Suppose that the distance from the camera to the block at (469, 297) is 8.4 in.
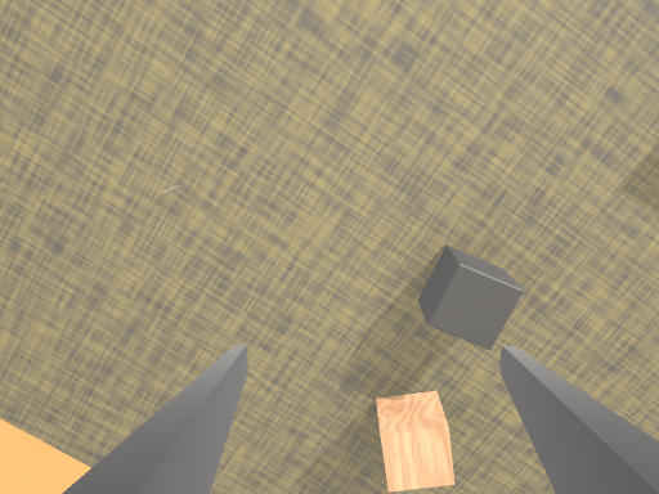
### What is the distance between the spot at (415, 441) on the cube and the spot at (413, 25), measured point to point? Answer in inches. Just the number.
6.8

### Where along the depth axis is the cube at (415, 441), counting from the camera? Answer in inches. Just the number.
9.1

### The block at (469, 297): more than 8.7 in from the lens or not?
no

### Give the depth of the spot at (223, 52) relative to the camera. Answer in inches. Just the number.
8.6

